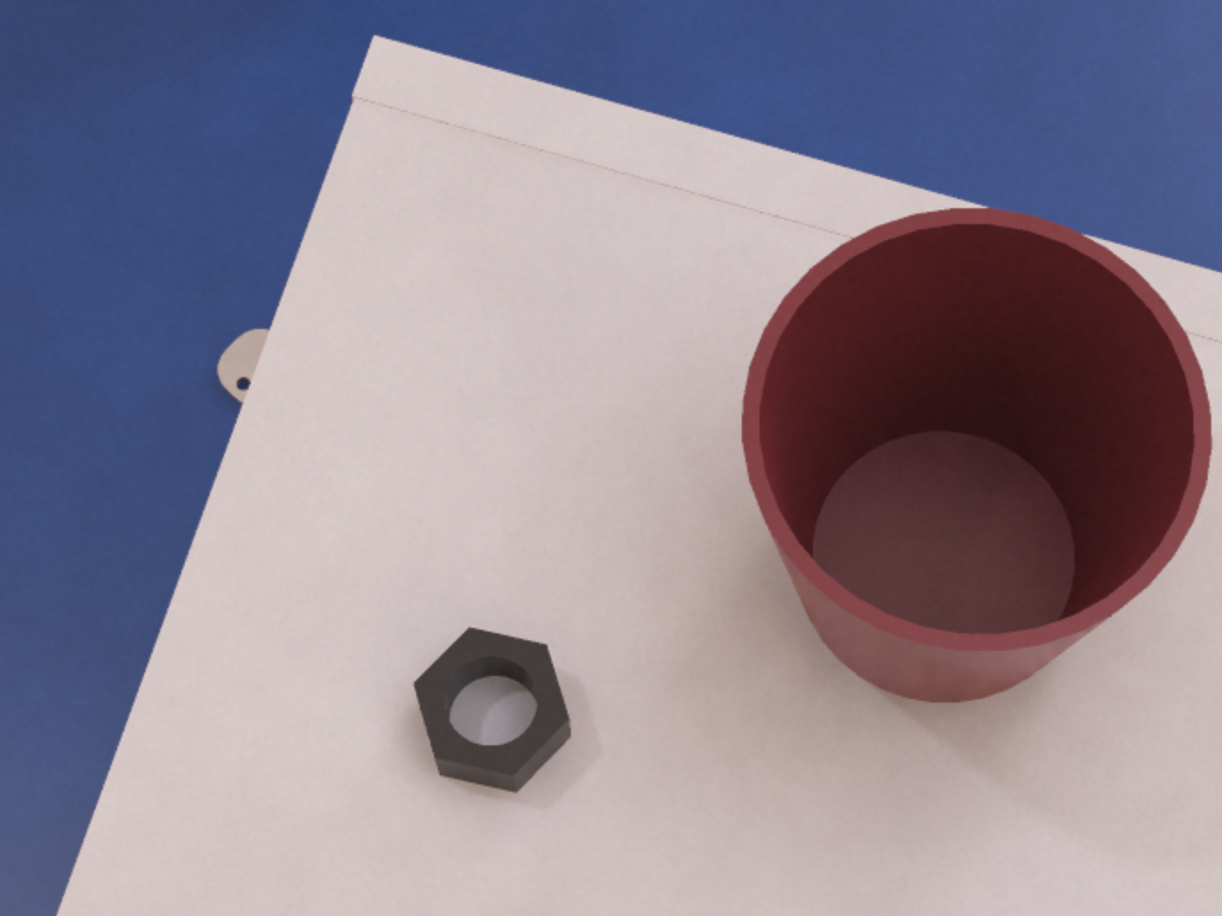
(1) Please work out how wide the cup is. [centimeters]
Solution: 7.9
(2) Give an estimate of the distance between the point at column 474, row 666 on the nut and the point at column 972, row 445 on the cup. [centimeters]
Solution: 10.4
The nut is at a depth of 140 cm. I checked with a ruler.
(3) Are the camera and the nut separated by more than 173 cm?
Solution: No
